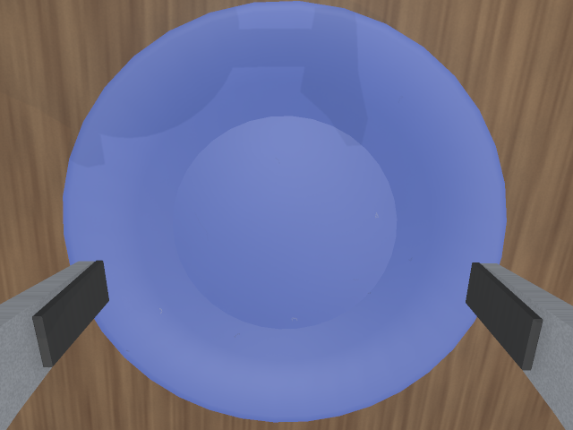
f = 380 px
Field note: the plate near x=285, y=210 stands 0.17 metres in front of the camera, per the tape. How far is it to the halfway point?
0.085 metres
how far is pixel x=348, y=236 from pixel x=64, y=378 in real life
Roughly 0.164 metres
